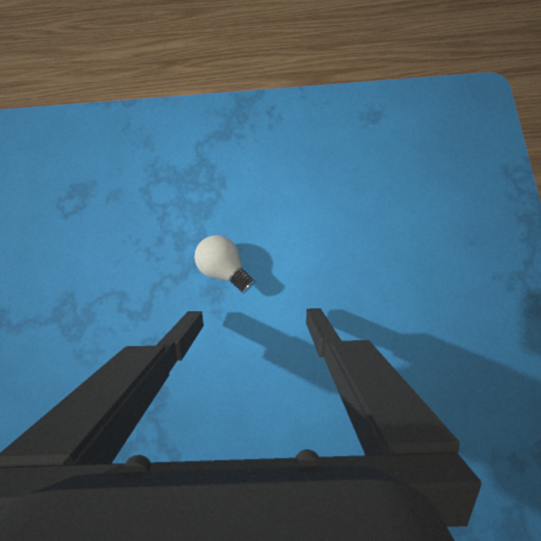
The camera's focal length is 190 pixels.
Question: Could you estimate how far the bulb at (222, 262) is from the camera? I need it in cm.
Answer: 12.1 cm

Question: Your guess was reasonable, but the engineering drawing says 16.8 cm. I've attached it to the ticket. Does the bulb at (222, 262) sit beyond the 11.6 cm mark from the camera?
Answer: yep

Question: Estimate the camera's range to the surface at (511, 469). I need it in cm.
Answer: 17.2 cm

